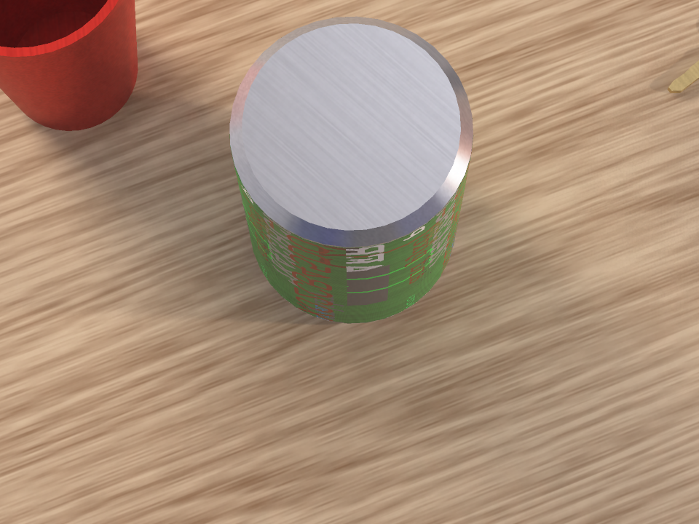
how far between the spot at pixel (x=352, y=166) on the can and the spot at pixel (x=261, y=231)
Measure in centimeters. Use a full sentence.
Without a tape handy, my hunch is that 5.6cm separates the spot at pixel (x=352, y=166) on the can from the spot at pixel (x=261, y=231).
A straight line from the spot at pixel (x=352, y=166) on the can to the spot at pixel (x=261, y=231) would be 4.5cm long.
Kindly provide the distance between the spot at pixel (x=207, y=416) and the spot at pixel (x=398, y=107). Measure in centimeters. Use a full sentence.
The straight-line distance between the spot at pixel (x=207, y=416) and the spot at pixel (x=398, y=107) is 14.8cm.
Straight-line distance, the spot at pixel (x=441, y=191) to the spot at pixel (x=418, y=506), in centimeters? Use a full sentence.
The vector from the spot at pixel (x=441, y=191) to the spot at pixel (x=418, y=506) has a length of 13.6cm.
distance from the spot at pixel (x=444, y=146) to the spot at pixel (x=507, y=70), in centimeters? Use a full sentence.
The straight-line distance between the spot at pixel (x=444, y=146) and the spot at pixel (x=507, y=70) is 13.2cm.
